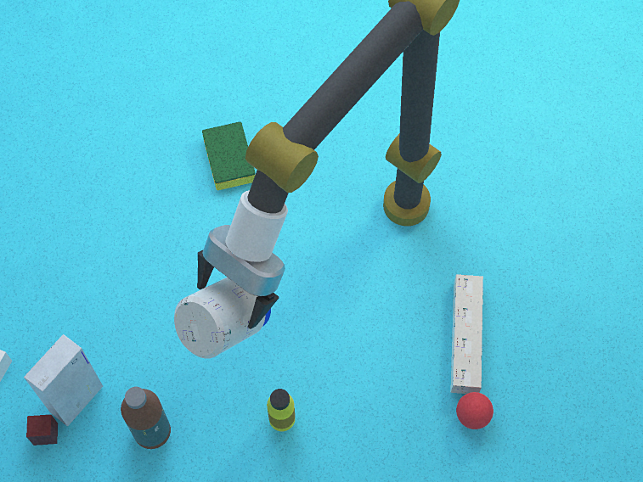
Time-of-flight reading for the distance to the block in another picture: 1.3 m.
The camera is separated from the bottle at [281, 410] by 1.67 m.
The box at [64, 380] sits 1.64 m from the camera.
